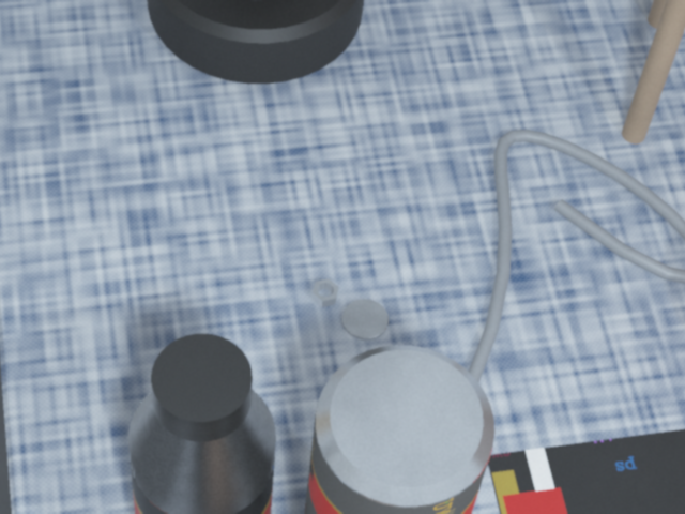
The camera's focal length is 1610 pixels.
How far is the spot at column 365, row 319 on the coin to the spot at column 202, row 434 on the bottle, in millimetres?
173 mm.
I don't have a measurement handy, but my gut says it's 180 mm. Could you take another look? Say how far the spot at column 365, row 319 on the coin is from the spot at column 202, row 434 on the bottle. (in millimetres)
173 mm.
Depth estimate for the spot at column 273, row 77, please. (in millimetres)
697 mm.
